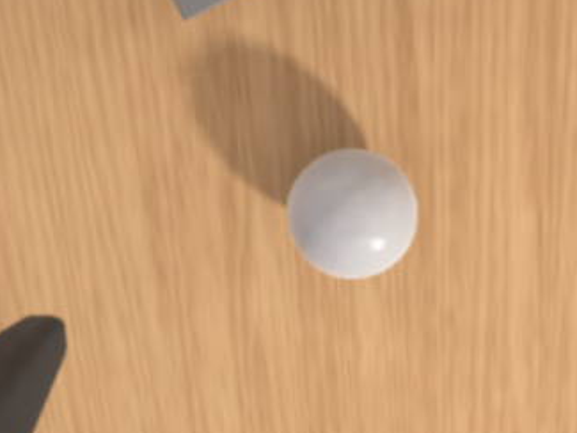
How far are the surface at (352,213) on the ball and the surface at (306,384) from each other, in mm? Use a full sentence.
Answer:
Going straight from the surface at (352,213) on the ball to the surface at (306,384) covers 96 mm.
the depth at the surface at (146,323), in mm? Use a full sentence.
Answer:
The surface at (146,323) sits 311 mm from the camera.
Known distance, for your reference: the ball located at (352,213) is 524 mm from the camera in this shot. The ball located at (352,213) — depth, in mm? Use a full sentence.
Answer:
The distance from the camera to the ball located at (352,213) is 524 mm.
